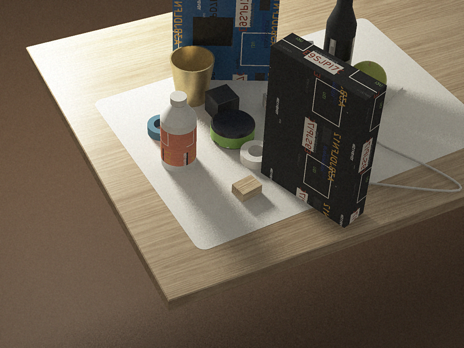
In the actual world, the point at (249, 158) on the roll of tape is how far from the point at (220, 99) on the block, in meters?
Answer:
0.15 metres
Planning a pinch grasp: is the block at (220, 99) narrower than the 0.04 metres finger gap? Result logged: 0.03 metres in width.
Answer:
yes
